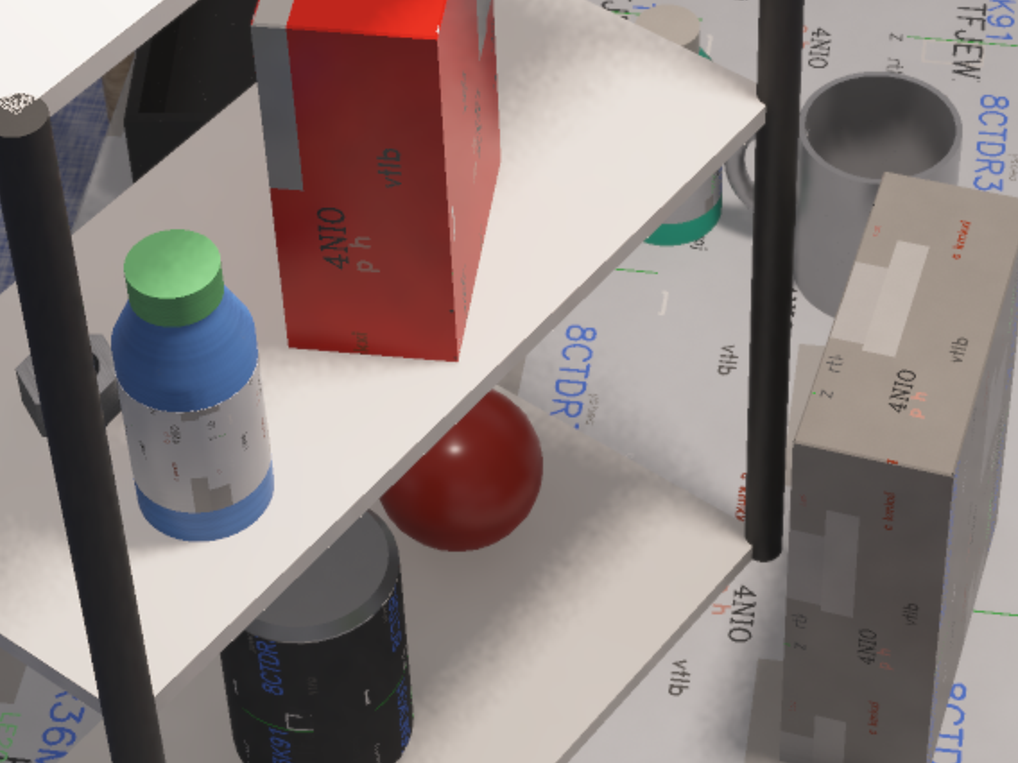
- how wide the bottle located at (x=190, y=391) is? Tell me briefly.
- It's about 4.5 centimeters across.
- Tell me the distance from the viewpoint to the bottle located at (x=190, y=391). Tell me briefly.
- That's 101.3 centimeters.
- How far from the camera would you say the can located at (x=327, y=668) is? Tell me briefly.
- The depth is 123.9 centimeters.
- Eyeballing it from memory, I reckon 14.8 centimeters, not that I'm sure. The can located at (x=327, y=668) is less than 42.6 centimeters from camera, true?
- No
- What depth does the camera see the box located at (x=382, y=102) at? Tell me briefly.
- About 103.7 centimeters from the camera.
